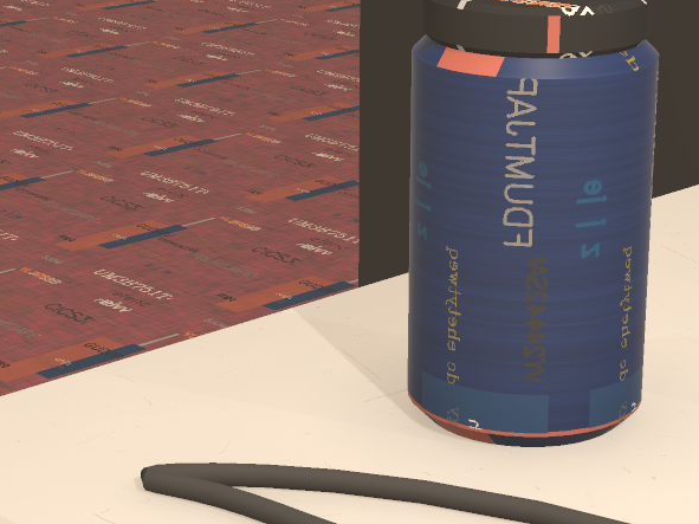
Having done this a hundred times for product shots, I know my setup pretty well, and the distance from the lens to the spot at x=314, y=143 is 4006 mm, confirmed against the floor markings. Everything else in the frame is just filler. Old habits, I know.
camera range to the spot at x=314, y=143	4006 mm
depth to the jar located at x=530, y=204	647 mm
